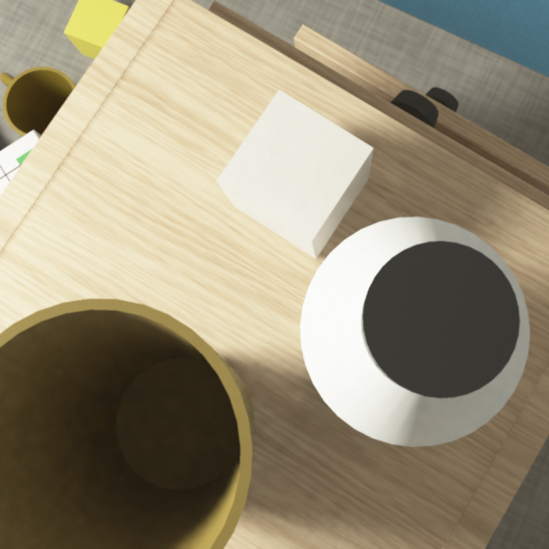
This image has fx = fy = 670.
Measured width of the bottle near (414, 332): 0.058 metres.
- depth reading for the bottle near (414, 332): 0.127 metres
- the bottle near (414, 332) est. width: 0.058 metres
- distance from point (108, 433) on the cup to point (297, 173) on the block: 0.125 metres
